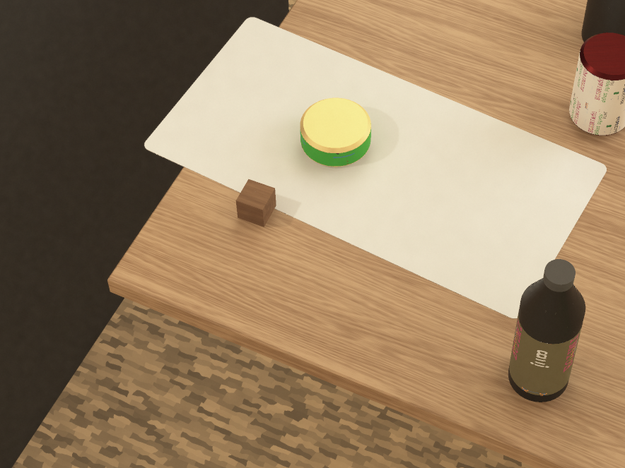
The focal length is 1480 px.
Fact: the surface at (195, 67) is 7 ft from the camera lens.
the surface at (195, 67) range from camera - 7 ft.
